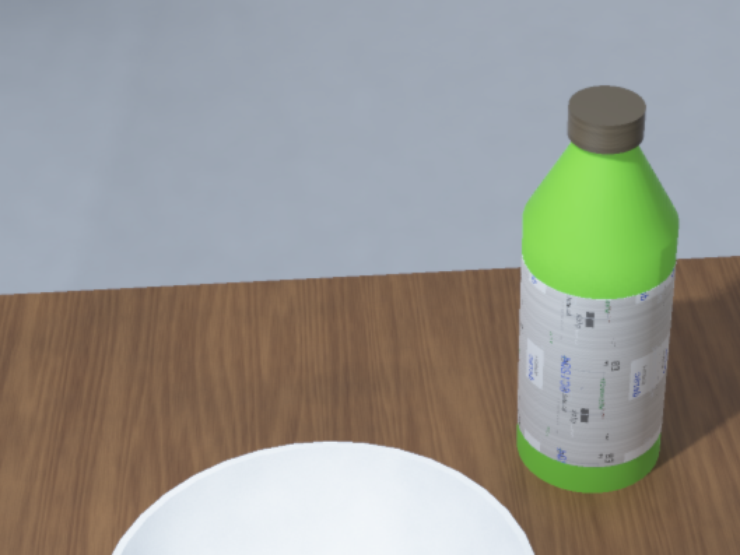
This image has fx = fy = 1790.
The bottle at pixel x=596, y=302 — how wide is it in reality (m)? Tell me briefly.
Looks like 0.062 metres.
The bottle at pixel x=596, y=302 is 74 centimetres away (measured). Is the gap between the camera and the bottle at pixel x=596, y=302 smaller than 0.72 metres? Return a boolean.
False
